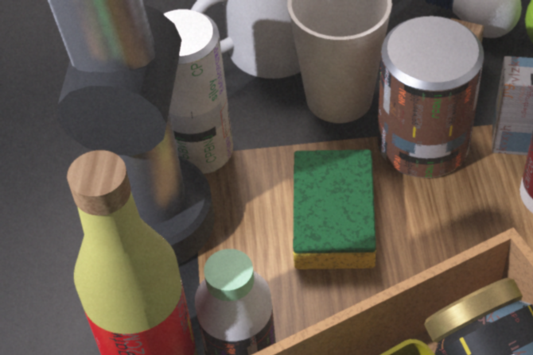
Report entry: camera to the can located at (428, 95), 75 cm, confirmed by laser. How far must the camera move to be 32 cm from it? 43 cm
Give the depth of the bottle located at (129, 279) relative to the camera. 59 cm
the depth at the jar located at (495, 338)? 59.5 cm
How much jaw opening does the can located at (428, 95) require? 7.1 cm
